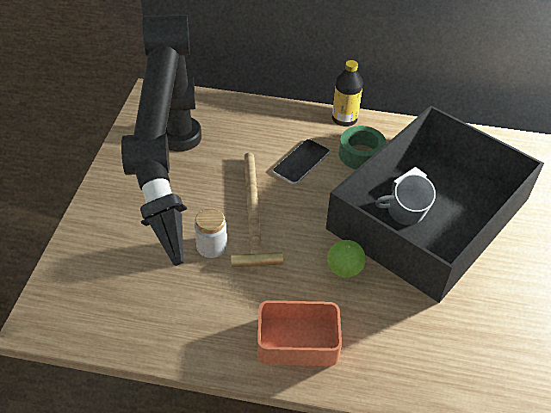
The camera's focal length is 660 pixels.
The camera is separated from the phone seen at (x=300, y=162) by 163 centimetres.
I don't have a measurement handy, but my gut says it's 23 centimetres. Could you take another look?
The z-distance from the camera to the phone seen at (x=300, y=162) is 163 centimetres.
